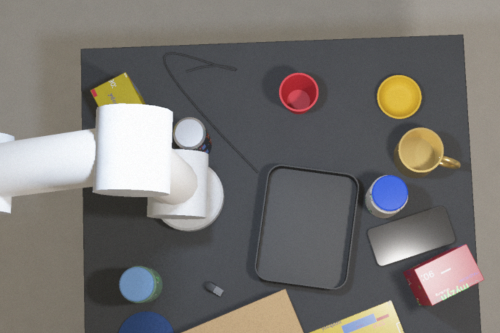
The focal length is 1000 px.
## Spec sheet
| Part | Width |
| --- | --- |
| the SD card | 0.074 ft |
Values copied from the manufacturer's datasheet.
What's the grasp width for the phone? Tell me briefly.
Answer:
The phone has a width of 0.2 ft.
